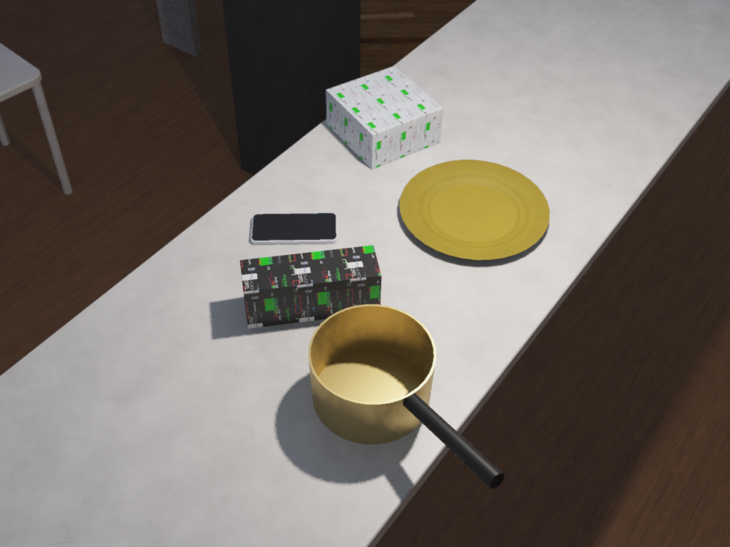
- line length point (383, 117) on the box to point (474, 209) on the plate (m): 0.23
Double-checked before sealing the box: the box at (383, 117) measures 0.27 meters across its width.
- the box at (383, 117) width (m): 0.27
